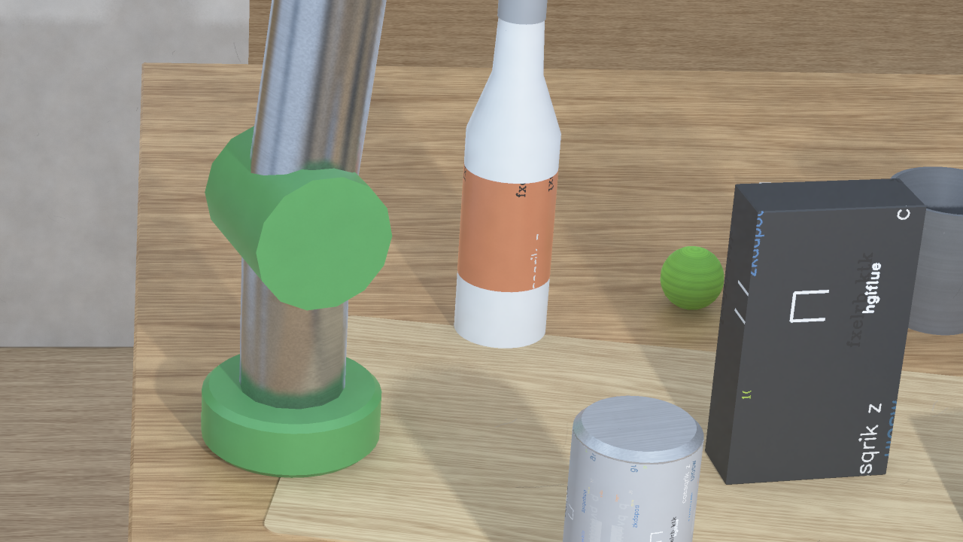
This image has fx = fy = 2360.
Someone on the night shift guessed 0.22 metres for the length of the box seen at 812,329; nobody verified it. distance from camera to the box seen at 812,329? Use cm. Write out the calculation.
Actual size ≈ 17.9 cm
Edge pixels: (798, 479), (832, 181)
Size in the image = √((832 - 798)² + (479 - 181)²) = 300 px
Depth = focal length × actual size / size in the image = 2360 × 17.9 / 300 = 140.8 cm
